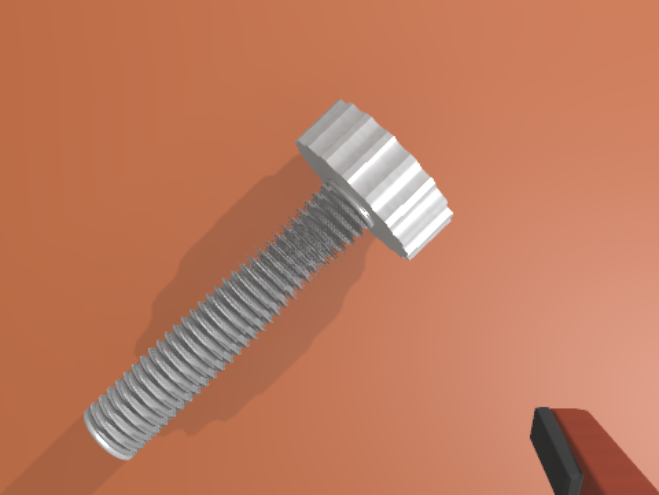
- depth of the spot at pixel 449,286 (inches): 7.5
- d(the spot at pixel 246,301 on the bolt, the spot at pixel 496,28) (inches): 3.8
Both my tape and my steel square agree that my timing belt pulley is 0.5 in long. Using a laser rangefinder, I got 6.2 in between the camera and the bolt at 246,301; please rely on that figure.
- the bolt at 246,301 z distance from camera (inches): 6.2
